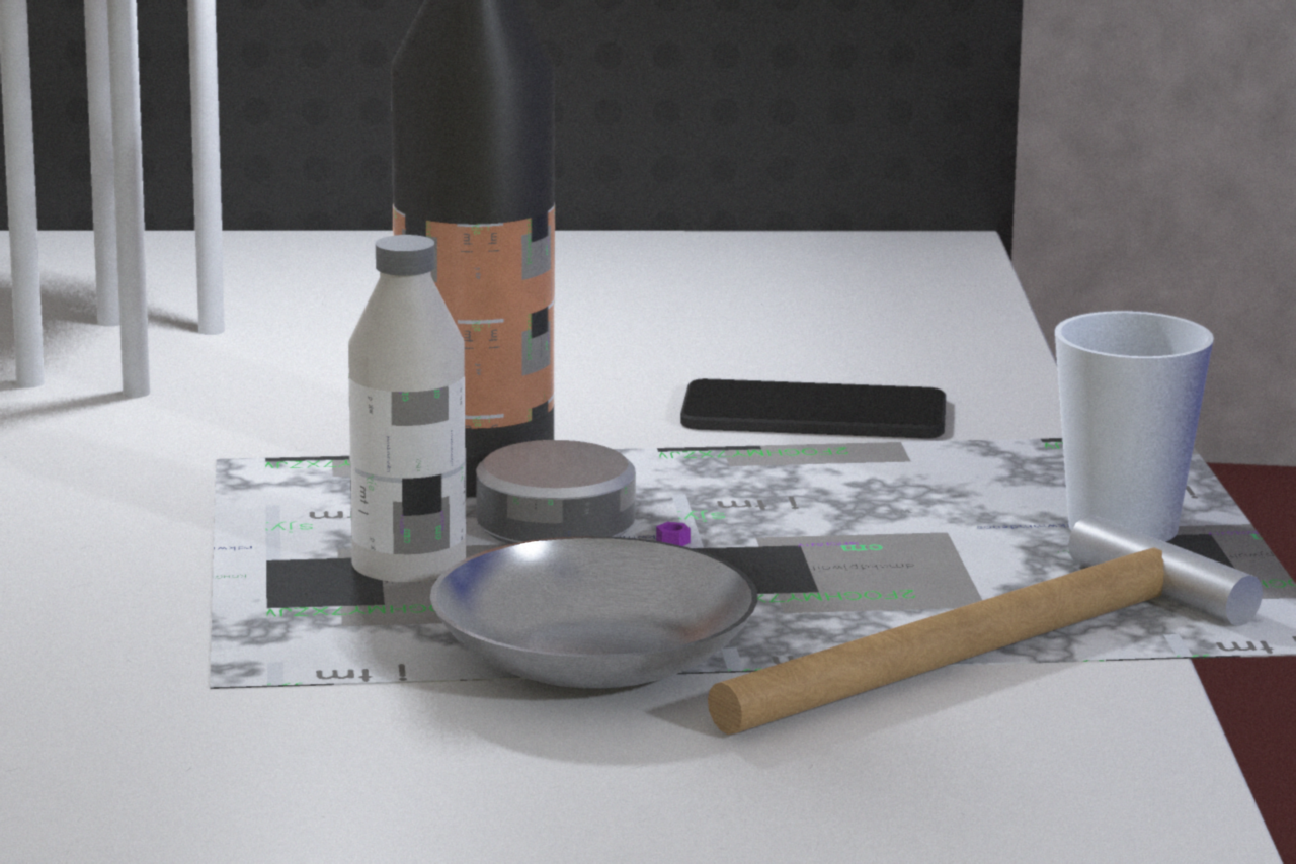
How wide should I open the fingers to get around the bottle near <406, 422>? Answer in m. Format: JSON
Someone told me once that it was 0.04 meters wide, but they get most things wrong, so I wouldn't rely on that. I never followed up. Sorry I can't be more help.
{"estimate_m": 0.06}
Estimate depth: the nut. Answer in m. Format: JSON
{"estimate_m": 1.9}
